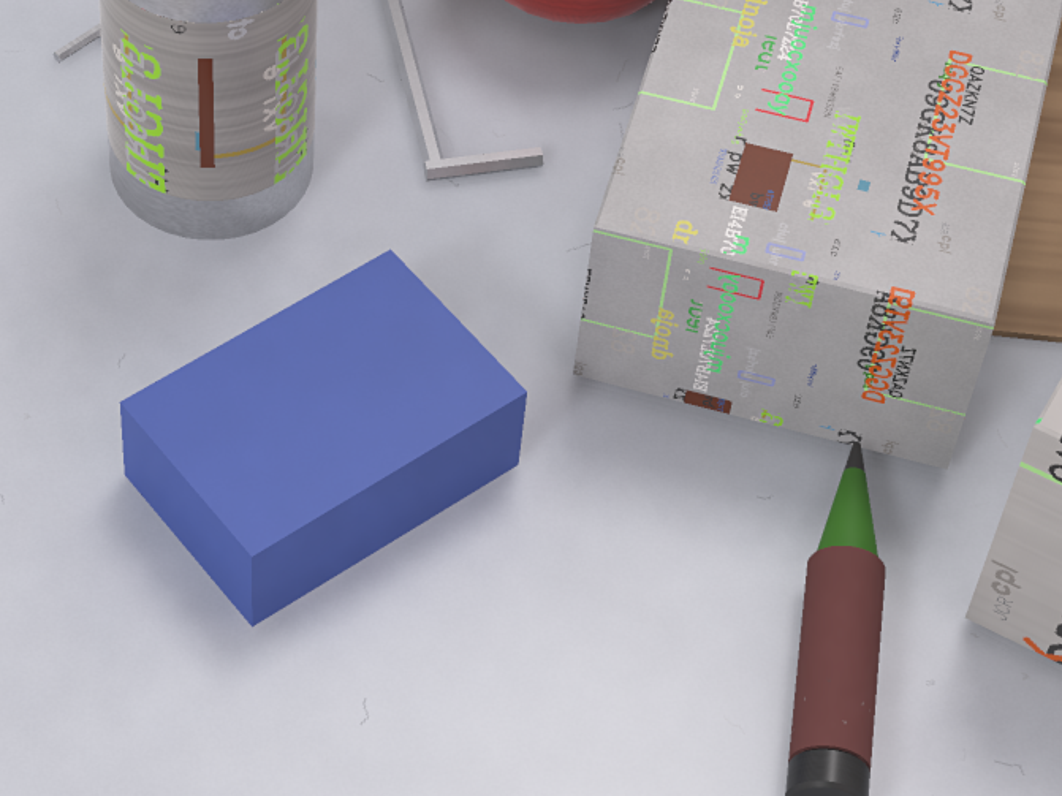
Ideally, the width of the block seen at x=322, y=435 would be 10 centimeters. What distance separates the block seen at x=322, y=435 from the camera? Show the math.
Actual size: about 8.2 cm
Opposite edges: (168, 525), (475, 338)
Size in pixels = sqrt((475 - 168)^2 + (525 - 338)^2) = 359 px
Focal length: about 2930 px
Depth = focal length * actual size / size in pixels = 2930 * 8.2 / 359 = 66.9 cm
